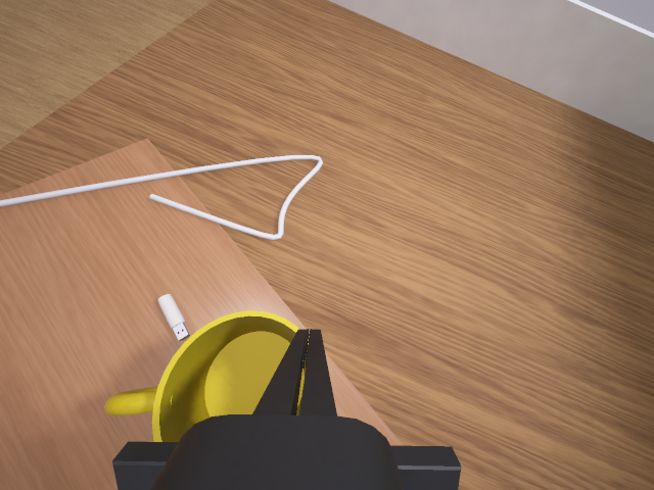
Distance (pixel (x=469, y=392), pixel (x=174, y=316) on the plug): 10.8 inches.
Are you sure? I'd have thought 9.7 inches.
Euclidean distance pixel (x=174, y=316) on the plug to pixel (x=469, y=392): 10.8 inches.
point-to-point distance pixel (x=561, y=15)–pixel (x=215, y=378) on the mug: 27.3 inches.
